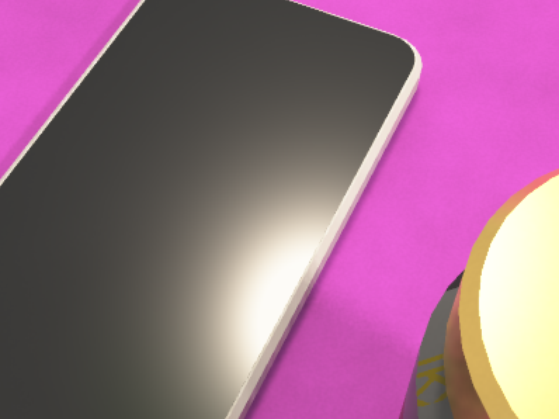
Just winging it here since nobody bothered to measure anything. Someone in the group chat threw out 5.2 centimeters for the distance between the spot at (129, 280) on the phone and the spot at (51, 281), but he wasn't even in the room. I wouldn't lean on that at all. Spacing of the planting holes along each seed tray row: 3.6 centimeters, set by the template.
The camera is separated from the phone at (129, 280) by 22.9 centimeters.
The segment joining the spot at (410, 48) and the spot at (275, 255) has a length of 7.3 centimeters.
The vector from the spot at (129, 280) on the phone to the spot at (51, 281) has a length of 1.7 centimeters.
